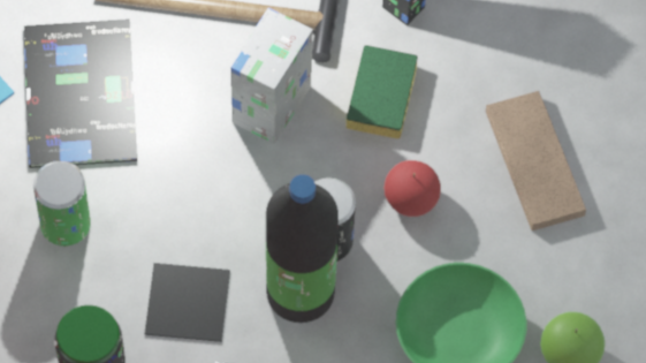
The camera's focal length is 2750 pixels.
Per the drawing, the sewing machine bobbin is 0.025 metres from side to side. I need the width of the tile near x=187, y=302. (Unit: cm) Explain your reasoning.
Depth ~ 349.1 cm
Edges: (148, 298), (225, 305)
Span in pixels = sqrt((225 - 148)**2 + (305 - 298)**2) = 77 px
Actual span = depth * span in pixels / focal length = 349.1 * 77 / 2750 = 9.8 cm
